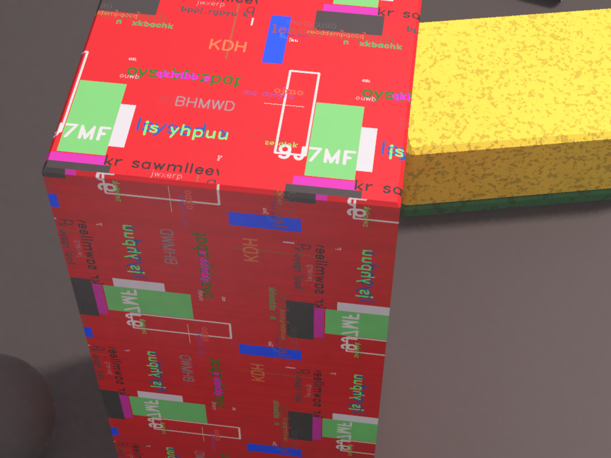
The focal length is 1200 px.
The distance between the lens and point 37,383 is 15.1 inches.
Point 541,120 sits 17.4 inches from the camera.
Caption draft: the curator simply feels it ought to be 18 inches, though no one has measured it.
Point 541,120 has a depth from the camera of 17.4 inches.
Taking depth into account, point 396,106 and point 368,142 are 0.5 inches apart.
